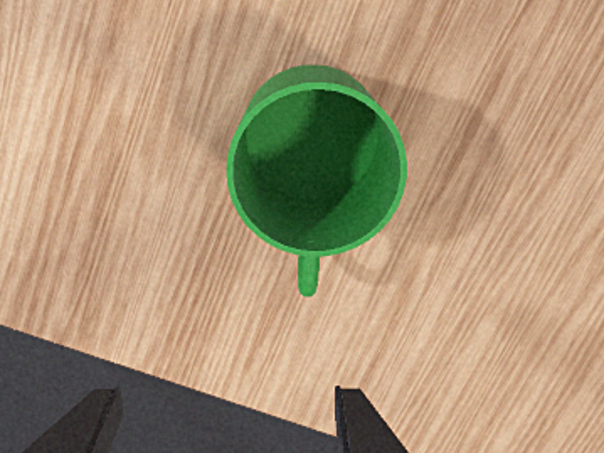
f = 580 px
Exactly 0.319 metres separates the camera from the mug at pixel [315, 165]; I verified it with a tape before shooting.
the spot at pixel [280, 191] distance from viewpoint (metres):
0.324
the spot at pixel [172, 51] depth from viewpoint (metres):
0.299
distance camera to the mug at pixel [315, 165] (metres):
0.319
